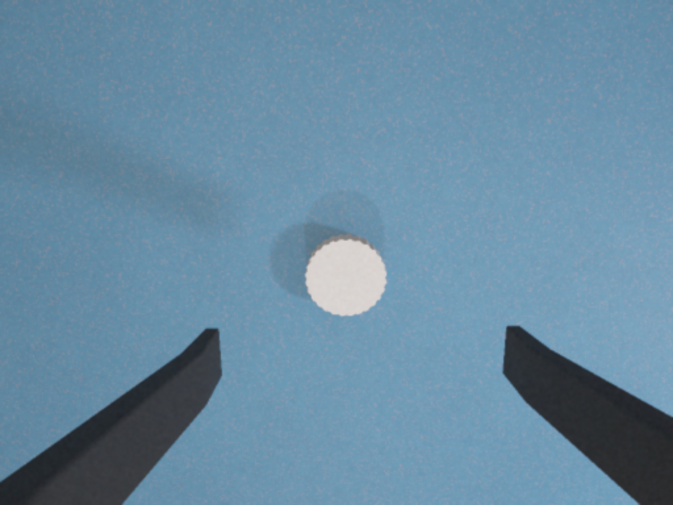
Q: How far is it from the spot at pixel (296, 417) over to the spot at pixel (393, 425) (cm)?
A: Around 5.8 cm.
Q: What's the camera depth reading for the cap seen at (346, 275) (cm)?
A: Around 22 cm.
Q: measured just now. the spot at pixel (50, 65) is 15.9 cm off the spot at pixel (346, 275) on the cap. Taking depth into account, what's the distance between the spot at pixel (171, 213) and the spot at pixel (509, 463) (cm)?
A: Around 22.7 cm.
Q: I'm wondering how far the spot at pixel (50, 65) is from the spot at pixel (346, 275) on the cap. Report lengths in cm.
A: 15.9 cm.
